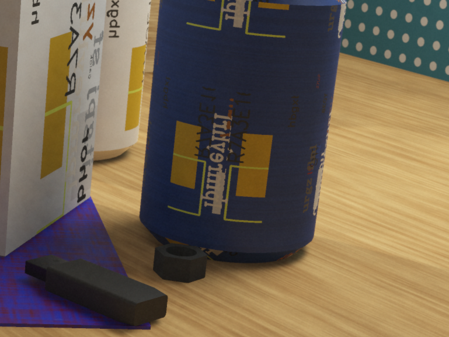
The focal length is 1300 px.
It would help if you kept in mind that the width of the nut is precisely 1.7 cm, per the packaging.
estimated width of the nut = 1.7 cm.
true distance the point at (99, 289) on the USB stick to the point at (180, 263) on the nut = 4.5 cm.
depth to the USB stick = 38.4 cm.
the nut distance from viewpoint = 42.2 cm.
